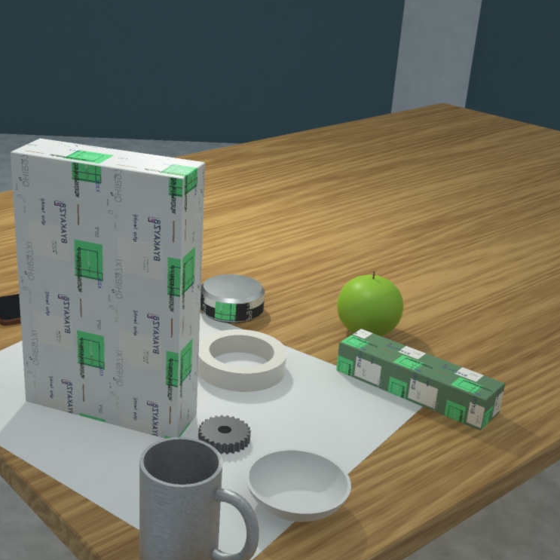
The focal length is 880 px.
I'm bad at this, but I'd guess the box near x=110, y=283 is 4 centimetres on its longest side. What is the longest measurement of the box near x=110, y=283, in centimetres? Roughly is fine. 29
